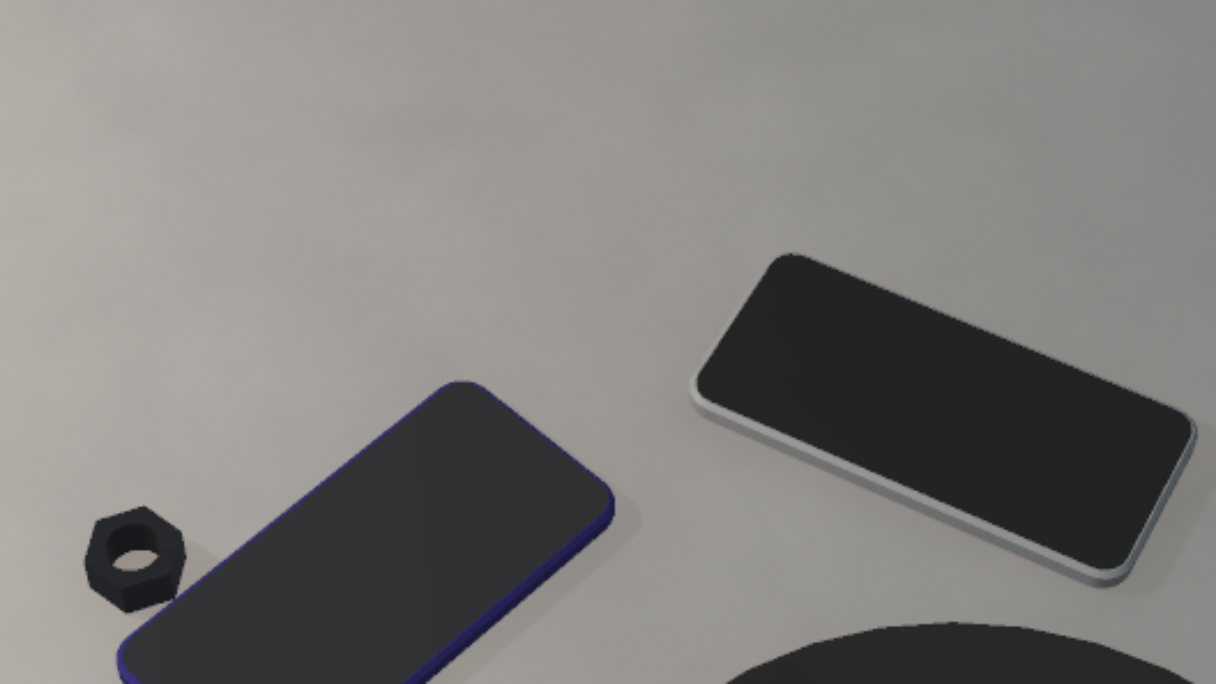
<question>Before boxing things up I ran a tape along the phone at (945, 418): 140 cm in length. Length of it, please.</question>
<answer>Roughly 142 mm. The 140 cm figure must have the wrong number or unit.</answer>
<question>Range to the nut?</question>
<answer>789 mm</answer>
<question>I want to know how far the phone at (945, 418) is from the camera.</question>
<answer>807 mm</answer>
